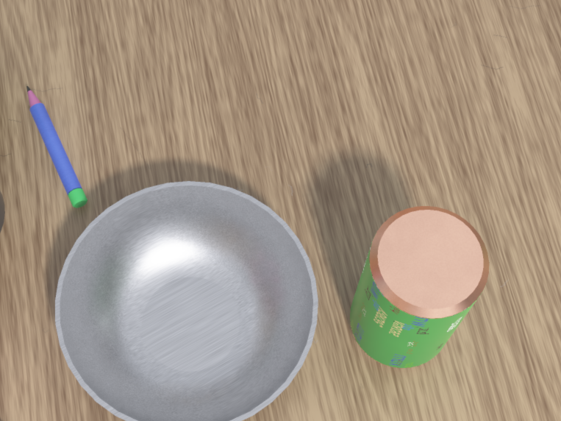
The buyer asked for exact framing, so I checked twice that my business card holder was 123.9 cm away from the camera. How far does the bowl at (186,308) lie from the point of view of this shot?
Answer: roughly 65.2 cm
